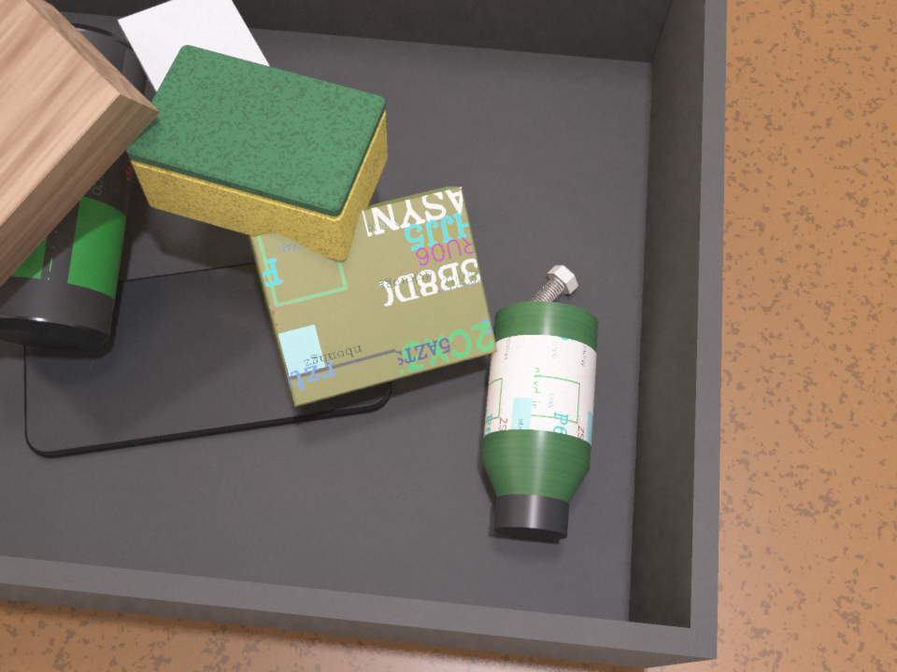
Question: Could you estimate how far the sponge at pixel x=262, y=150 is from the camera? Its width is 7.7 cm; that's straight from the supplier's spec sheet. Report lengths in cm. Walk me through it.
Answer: Physical size = 7.7 cm (from the question)
Edges: (153, 119), (377, 183)
Size in pixels = √((377 - 153)² + (183 - 119)²) = 233 px
Focal length ≈ 1030 px
Depth = focal length · physical size / size in pixels = 1030 · 7.7 / 233 = 34.0 cm
